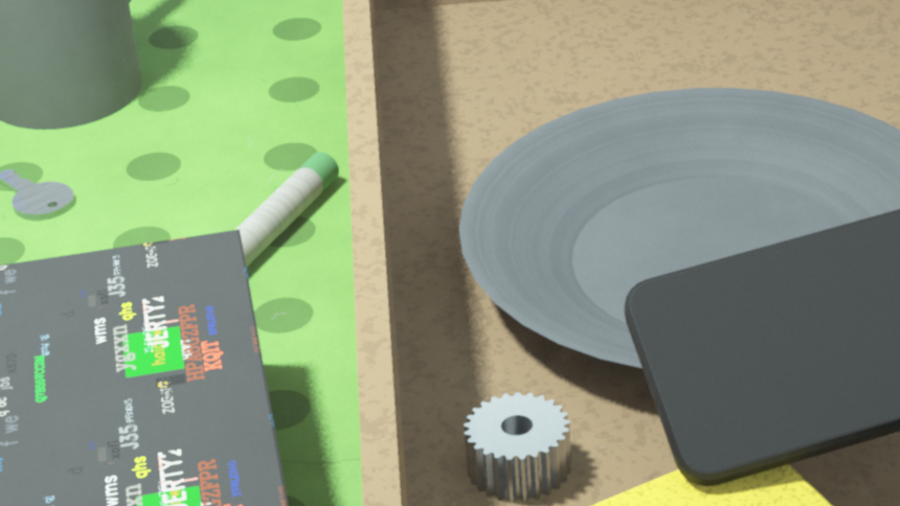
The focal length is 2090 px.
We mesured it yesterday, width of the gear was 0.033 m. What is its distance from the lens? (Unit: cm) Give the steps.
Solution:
Physical span ≈ 3.3 cm, as given
Edges: (466, 450), (570, 444)
Span in pixels = √((570 − 466)² + (450 − 444)²) = 104 px
Distance = focal length × physical span / span in pixels = 2090 × 3.3 / 104 = 66.3 cm
